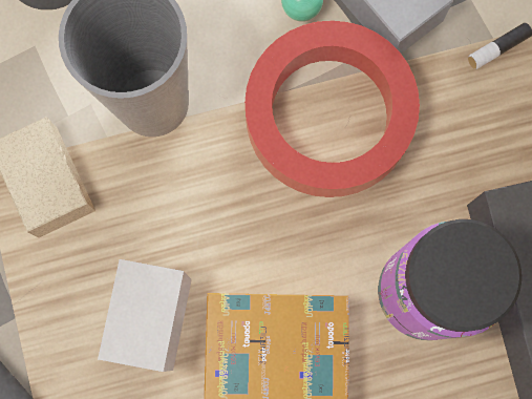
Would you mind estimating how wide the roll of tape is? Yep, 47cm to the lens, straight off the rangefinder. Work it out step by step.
Depth = 47.0 cm (as stated)
Edge pixels: (246, 109), (419, 109)
Apparent size = 419 - 246 = 173 px
Focal length ≈ 740 px
Physical size = depth · apparent size / focal length = 47.0 · 173 / 740 = 11.0 cm
